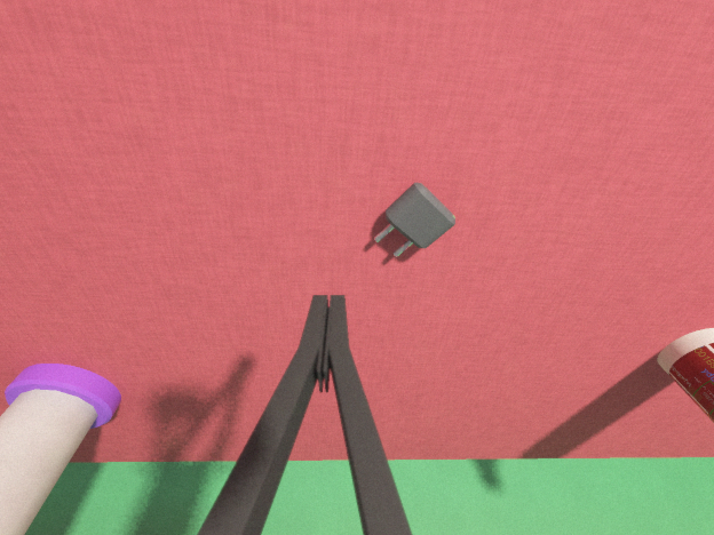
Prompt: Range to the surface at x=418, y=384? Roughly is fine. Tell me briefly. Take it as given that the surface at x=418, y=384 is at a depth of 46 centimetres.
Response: Depth: 46 centimetres.

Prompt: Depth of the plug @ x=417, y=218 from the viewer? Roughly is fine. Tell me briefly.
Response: 27 centimetres from the camera.

